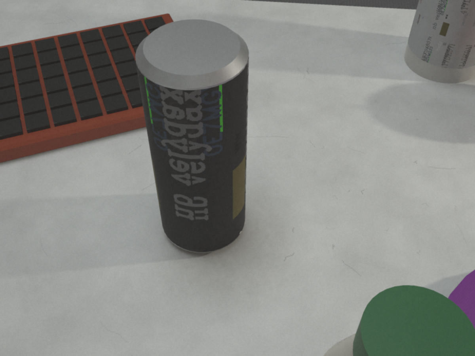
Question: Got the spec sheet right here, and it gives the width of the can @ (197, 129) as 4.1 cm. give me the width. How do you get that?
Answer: Real size: about 4.1 cm (as stated)
There's nothing to calculate: the width is 4.1 cm.
